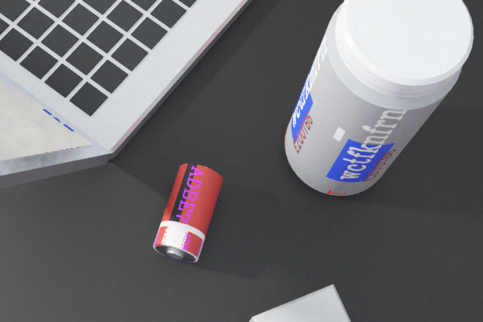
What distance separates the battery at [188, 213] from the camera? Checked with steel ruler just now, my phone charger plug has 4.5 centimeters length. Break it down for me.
Real size: about 5.4 cm
Endpoints: (173, 258), (204, 166)
Size in pixels = sqrt((204 - 173)^2 + (258 - 166)^2) = 97 px
Focal length: about 750 px
Depth = focal length * real size / size in pixels = 750 * 5.4 / 97 = 41.8 cm
